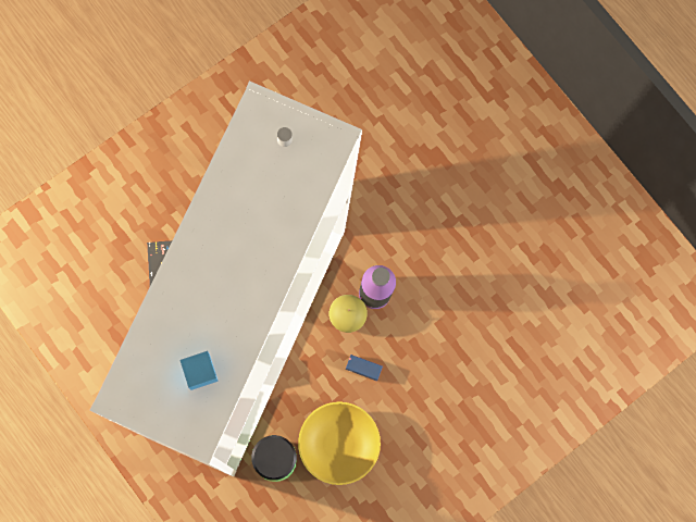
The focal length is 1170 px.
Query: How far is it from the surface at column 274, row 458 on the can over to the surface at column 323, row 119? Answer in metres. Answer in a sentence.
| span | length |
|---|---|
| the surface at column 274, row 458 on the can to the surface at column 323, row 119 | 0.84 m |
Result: No need to estimate: it's 0.84 m.
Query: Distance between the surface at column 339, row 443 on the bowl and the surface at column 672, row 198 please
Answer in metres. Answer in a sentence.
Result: I get 0.96 m.
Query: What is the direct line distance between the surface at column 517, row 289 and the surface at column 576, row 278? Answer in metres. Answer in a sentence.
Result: I get 0.15 m.
